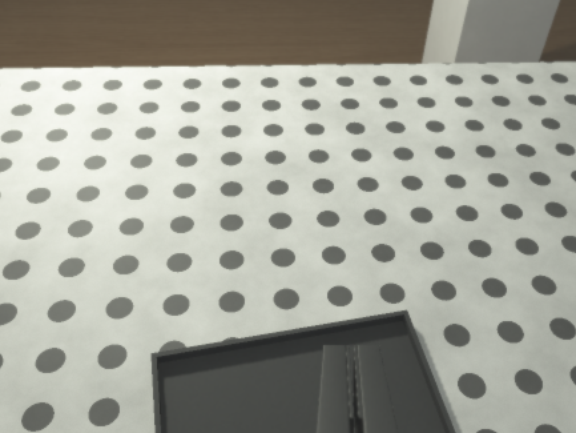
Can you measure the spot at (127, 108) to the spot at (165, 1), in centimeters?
164.1 cm
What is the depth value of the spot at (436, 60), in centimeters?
160.3 cm
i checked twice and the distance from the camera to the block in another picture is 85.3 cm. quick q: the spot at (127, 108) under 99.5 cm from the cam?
Yes
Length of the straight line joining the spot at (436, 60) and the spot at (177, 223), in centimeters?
120.5 cm
